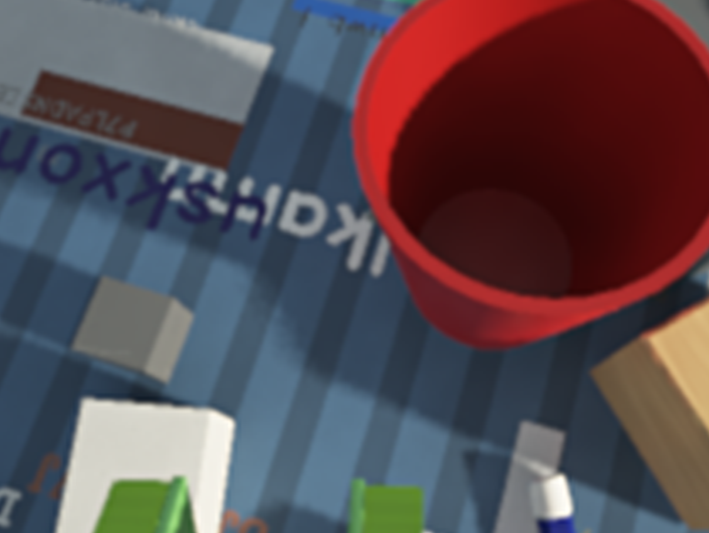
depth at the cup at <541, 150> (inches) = 8
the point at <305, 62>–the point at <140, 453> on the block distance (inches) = 6
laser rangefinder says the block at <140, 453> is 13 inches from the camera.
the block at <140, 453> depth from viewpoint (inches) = 13
